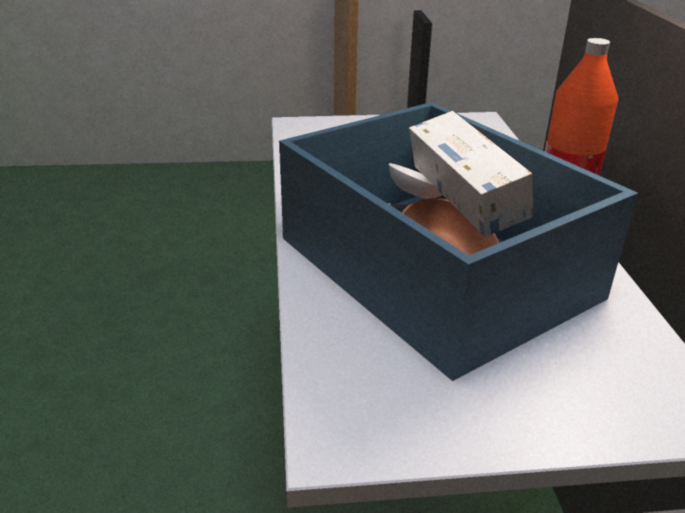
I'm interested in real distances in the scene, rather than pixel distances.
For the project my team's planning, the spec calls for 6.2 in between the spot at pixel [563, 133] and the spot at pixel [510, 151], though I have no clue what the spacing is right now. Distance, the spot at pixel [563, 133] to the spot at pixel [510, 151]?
3.2 in
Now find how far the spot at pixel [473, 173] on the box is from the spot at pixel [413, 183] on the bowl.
5.1 in
